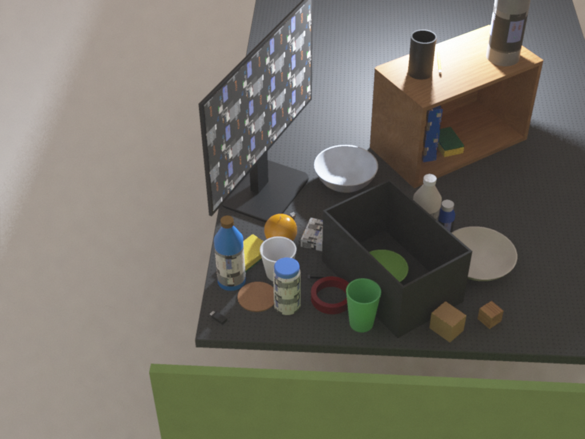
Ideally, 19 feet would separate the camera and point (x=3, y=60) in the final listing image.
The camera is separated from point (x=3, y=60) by 13.7 feet.
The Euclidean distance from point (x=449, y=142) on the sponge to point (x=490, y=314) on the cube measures 2.1 feet.
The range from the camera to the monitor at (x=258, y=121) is 7.5 feet.
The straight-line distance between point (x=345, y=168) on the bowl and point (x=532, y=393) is 3.5 feet.
